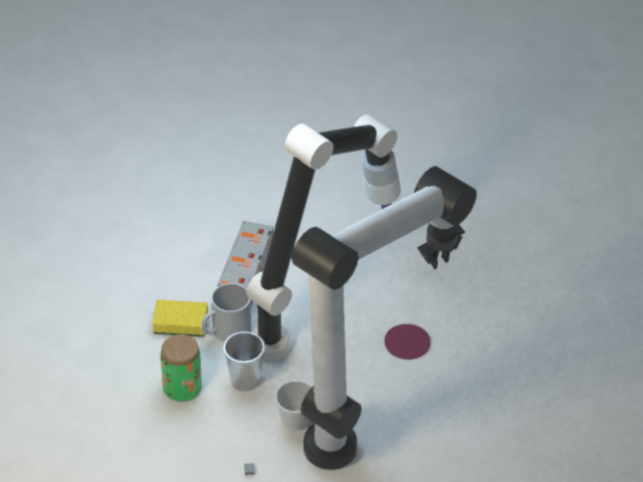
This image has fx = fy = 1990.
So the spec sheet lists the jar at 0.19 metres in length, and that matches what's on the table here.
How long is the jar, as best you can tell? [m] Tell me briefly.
No need to estimate: it's 0.19 metres.

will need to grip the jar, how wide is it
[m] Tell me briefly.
0.11 metres

